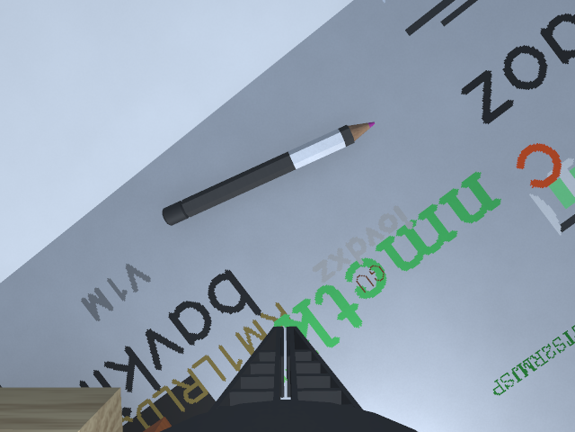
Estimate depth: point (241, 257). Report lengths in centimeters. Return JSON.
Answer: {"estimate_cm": 22.7}
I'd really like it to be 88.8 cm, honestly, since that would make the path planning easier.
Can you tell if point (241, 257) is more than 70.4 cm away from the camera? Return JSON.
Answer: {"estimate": false}
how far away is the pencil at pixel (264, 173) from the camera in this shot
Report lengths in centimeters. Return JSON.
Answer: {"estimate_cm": 21.5}
